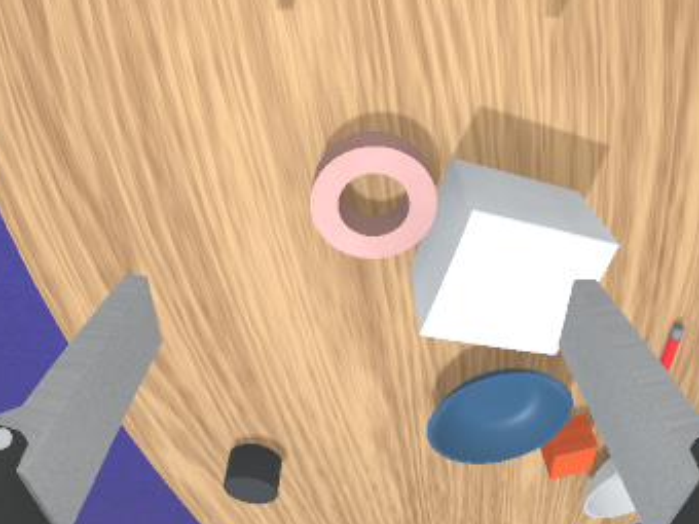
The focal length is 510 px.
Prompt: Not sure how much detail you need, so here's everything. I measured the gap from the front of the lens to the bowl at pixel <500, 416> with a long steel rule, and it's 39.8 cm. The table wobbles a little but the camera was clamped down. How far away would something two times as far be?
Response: 79.6 cm

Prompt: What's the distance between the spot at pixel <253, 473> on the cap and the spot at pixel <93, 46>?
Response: 34.2 cm

